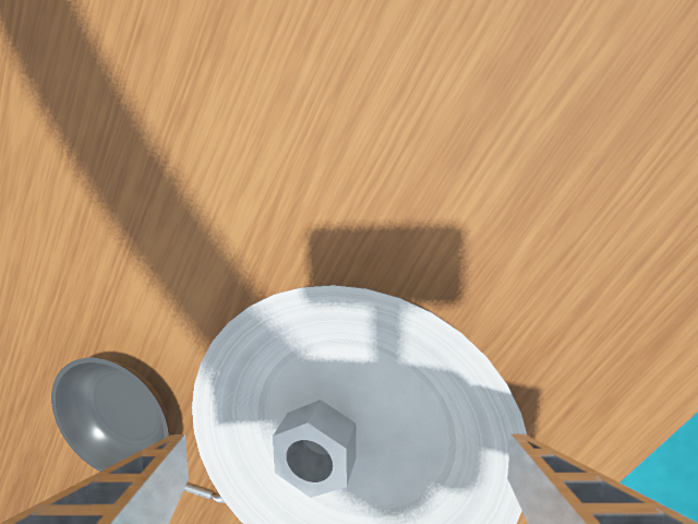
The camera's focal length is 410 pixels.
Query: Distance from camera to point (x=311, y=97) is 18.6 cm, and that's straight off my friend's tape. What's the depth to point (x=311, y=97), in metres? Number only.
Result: 0.186
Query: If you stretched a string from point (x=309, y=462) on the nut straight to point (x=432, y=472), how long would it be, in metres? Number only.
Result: 0.065
